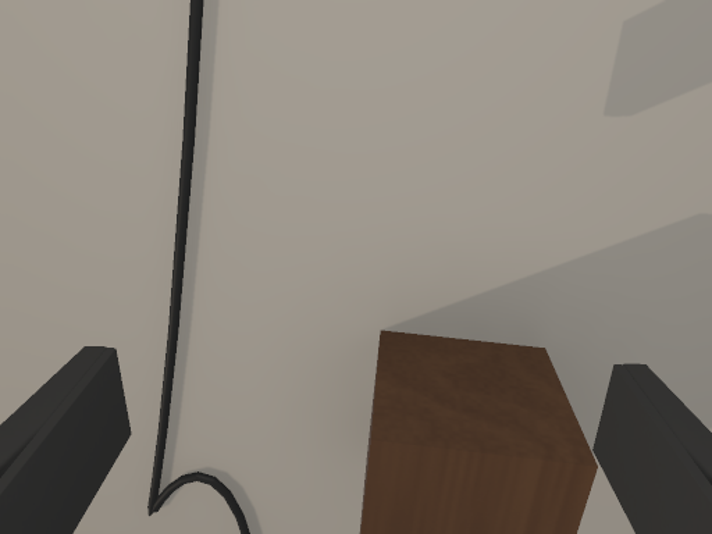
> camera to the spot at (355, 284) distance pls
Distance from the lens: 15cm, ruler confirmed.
15cm.
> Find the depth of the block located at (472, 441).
About 11.5cm.
